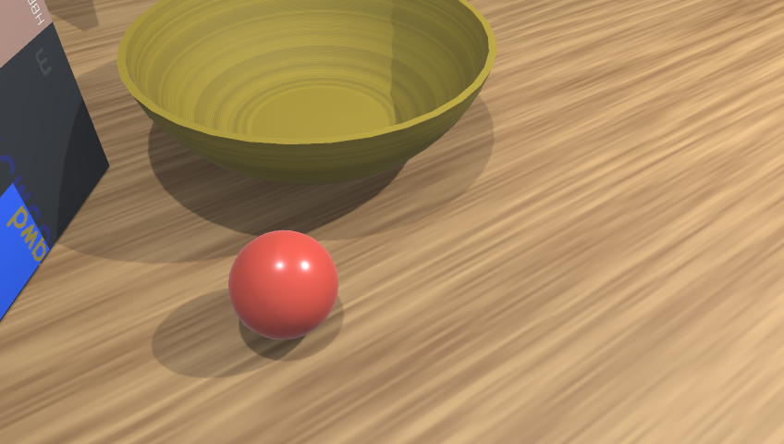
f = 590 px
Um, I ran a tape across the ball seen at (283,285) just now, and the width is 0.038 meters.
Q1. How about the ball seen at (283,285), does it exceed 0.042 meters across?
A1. nope

